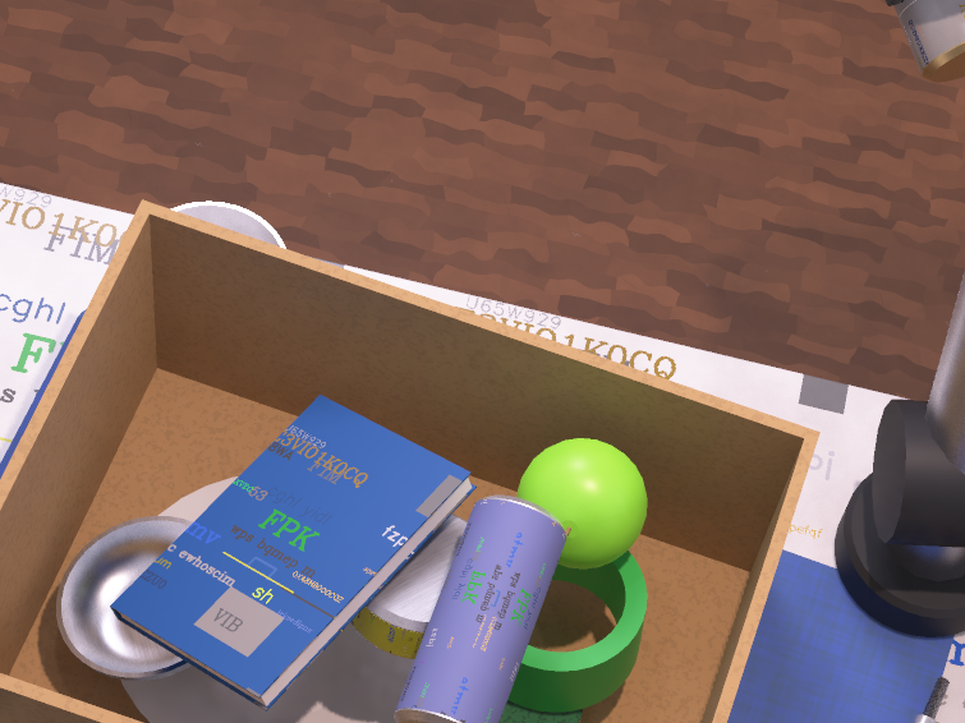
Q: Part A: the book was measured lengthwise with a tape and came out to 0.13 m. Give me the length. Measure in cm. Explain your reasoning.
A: Real size = 13.0 cm (your figure)
Answer: 13.0 cm
